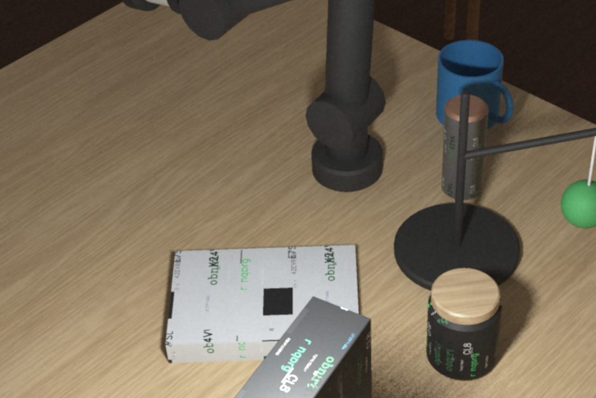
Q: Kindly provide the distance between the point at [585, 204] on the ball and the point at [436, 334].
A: 0.24 meters or so.
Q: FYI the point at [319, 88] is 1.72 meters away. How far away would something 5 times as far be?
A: That would be 8.6 meters.
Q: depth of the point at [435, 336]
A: The camera is 1.28 meters from the point at [435, 336].
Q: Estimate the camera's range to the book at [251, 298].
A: 1.38 meters.
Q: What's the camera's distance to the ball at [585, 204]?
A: That's 1.36 meters.
